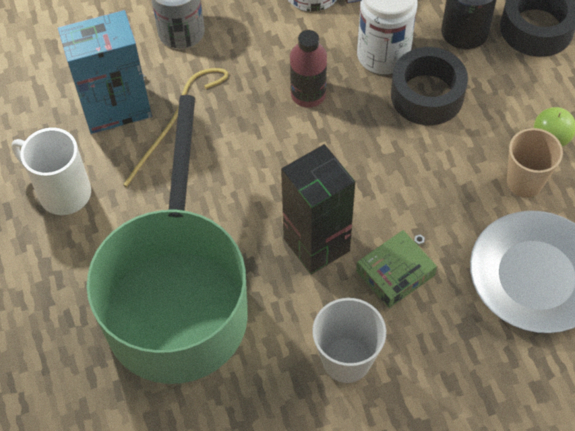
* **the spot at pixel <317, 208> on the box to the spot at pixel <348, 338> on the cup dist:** 0.2 m
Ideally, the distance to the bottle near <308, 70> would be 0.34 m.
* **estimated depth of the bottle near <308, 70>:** 1.49 m
